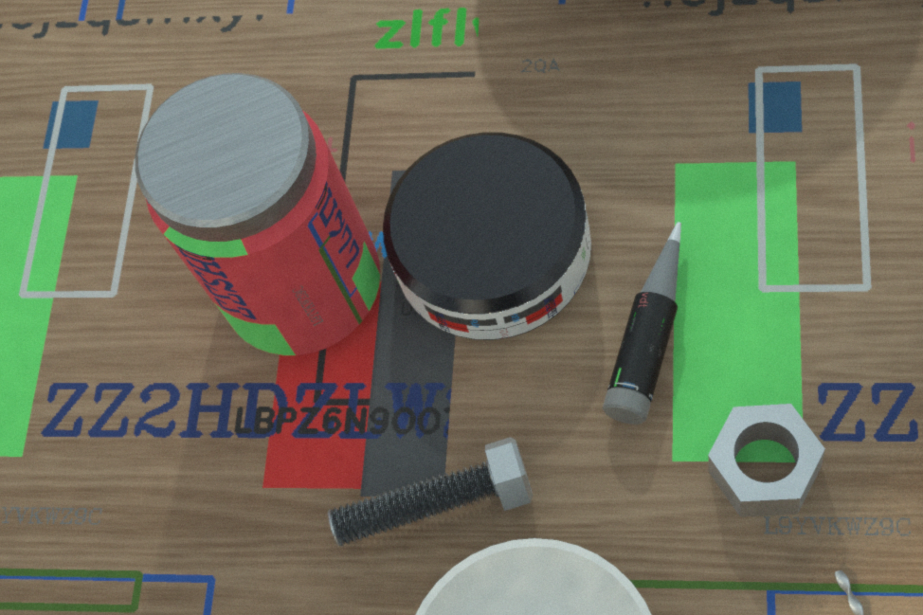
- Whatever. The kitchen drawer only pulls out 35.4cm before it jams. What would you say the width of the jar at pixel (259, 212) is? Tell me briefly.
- Something like 6.8cm.
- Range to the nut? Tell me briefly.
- I'd estimate 56.8cm.
